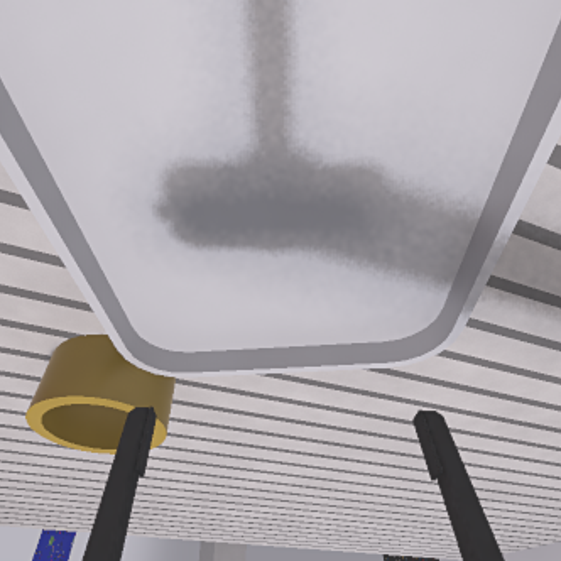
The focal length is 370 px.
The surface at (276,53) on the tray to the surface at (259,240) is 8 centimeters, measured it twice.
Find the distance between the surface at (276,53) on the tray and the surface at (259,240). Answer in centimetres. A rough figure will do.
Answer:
8 centimeters, going by the figure you gave.
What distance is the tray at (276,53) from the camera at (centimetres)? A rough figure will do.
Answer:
It's 13 centimeters away.
